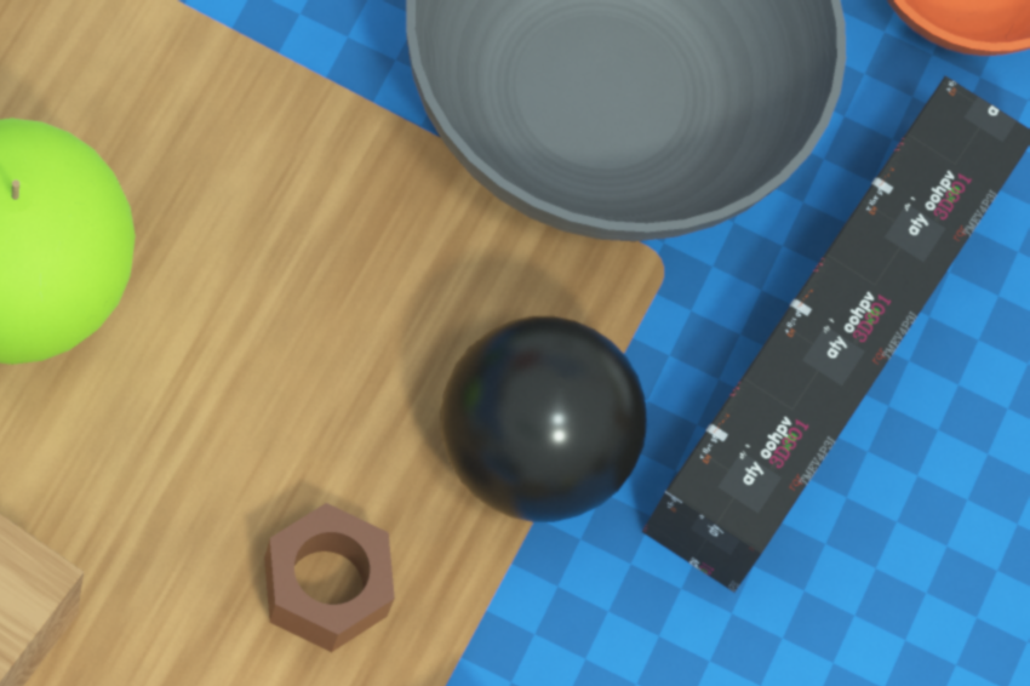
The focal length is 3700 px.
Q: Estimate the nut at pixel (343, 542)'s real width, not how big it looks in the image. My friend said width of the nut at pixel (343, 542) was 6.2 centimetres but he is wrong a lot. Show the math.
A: Depth ≈ 118.4 cm
Endpoints: (267, 547), (390, 607)
Size in pixels = sqrt((390 - 267)^2 + (607 - 547)^2) = 137 px
Physical size = depth * size in pixels / focal length = 118.4 * 137 / 3700 = 4.4 cm
